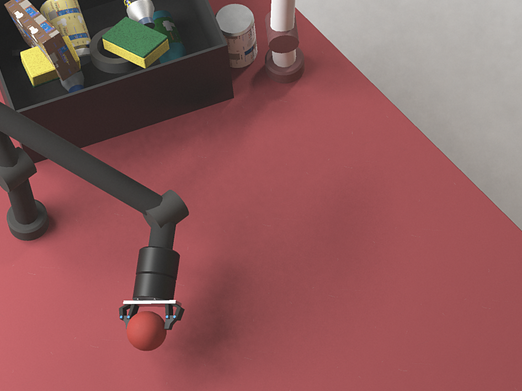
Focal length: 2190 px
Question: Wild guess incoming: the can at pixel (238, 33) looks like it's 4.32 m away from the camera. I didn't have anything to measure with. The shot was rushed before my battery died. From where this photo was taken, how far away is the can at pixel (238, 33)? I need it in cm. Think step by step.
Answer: Real span ≈ 12.1 cm
Opposite edges: (230, 4), (248, 64)
Span in the image = √((248 - 230)² + (64 - 4)²) = 63 px
Depth = focal length × real span / span in the image = 2190 × 12.1 / 63 = 420.6 cm
